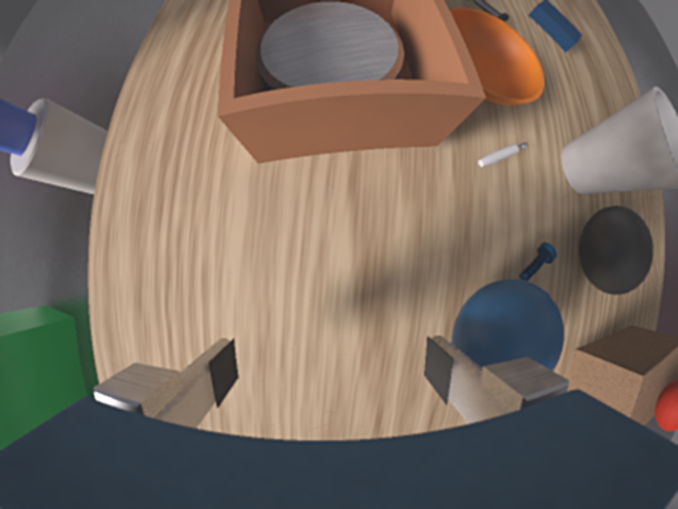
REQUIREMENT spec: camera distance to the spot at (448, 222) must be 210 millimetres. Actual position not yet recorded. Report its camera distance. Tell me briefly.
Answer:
The spot at (448, 222) sits 159 millimetres from the camera.
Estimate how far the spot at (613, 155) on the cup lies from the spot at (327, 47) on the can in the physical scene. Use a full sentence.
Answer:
Between the spot at (327, 47) on the can and the spot at (613, 155) on the cup, the distance is 191 millimetres.
